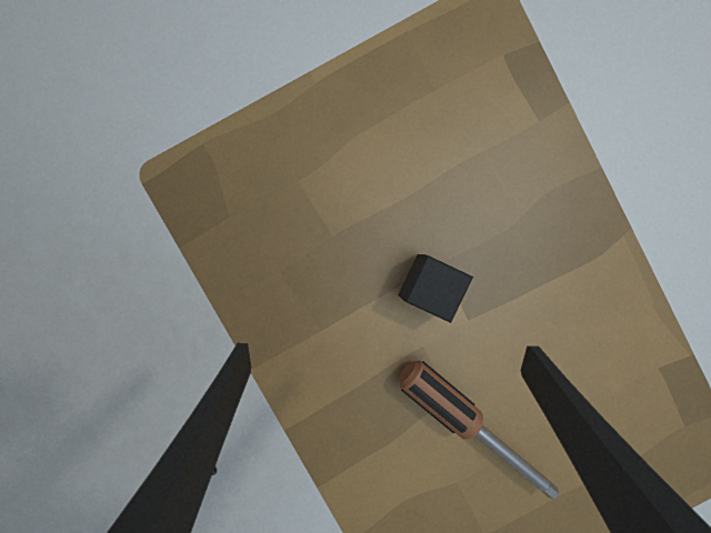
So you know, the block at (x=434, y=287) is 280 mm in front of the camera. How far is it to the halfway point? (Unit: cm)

14 centimetres.

